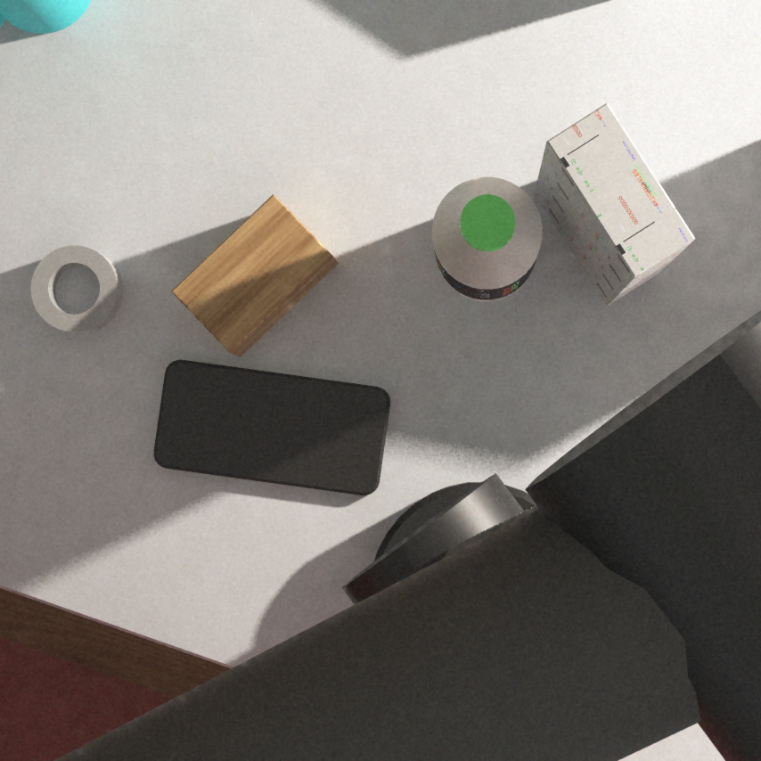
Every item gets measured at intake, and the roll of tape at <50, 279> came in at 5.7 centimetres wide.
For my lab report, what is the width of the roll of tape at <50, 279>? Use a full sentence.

Measured across, the roll of tape at <50, 279> comes to 5.7 centimetres.

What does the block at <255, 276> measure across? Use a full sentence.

For the block at <255, 276>, the width is 5.7 centimetres.

